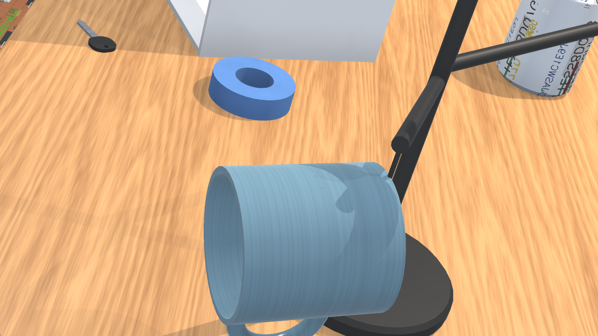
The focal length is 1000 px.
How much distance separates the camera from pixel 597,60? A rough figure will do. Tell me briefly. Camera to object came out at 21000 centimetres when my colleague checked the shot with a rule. Roughly 107 centimetres. The 21000 centimetres figure must have the wrong number or unit.
